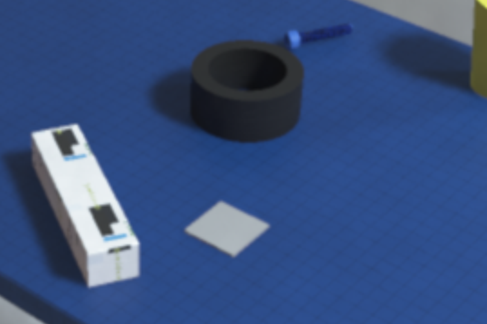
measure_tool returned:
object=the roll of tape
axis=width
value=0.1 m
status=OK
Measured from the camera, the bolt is 1.32 m away.
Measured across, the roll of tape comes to 0.1 m.
